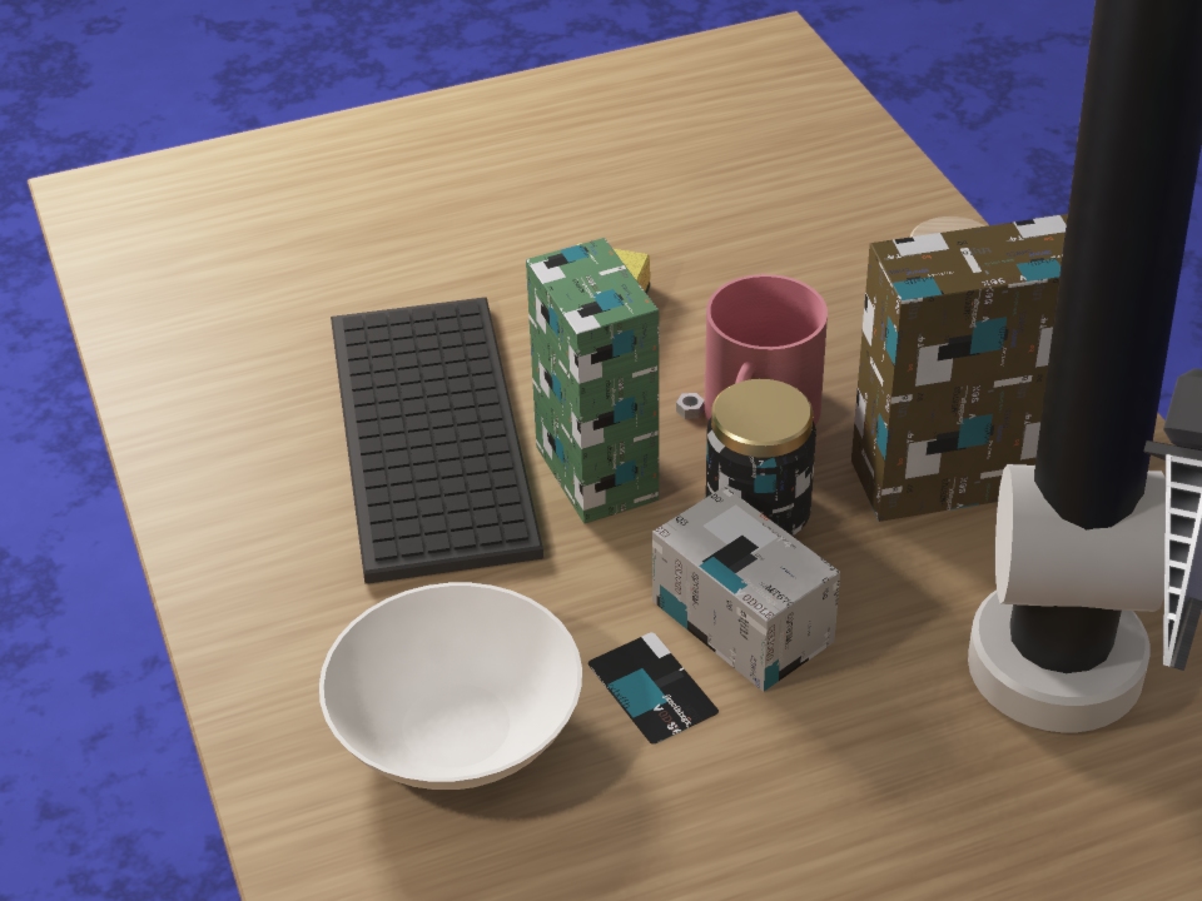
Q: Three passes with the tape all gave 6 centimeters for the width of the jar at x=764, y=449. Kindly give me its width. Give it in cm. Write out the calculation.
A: Physical span = 6.0 cm (as stated)
So the width is 6.0 cm.
